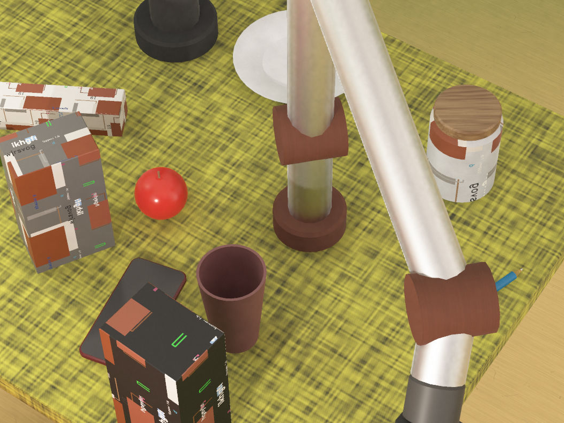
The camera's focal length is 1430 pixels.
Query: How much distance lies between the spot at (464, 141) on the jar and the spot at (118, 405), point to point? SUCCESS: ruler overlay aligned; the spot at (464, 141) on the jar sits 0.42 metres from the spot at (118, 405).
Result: 0.42 metres
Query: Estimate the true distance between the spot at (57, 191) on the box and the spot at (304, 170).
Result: 0.23 metres
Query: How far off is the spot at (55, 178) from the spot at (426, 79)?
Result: 0.46 metres
